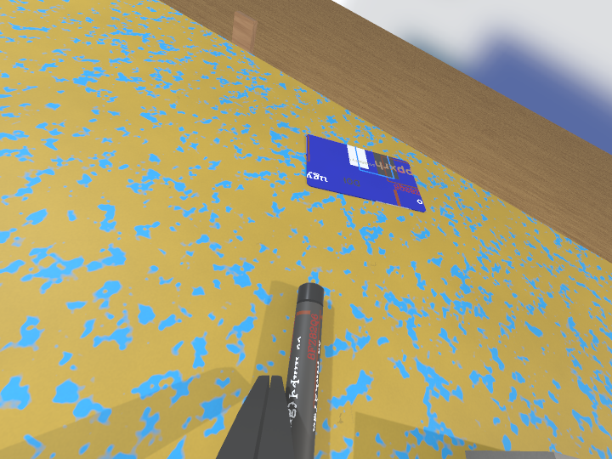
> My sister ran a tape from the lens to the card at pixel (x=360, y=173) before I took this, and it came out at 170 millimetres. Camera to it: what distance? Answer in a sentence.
The stated value is 170 millimetres.
